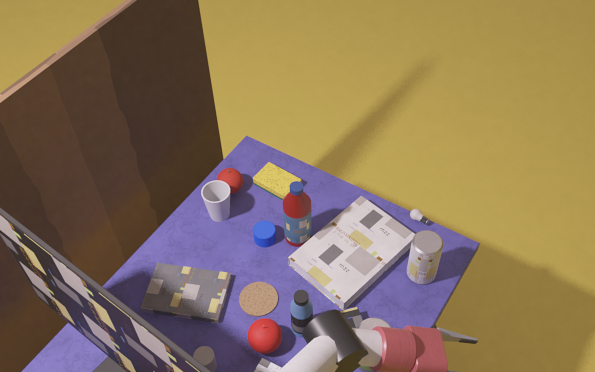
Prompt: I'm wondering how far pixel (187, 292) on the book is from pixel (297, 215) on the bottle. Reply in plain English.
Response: Roughly 29.7 cm in a straight line.

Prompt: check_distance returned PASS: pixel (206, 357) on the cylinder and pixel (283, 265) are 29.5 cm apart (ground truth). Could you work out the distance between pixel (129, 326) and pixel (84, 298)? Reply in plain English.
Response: 12.6 cm

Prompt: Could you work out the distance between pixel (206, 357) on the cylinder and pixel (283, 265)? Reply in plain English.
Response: I get 29.5 cm.

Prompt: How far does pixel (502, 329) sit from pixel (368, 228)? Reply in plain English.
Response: I get 78.7 cm.

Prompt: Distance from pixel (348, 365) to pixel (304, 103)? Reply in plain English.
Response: I get 182.5 cm.

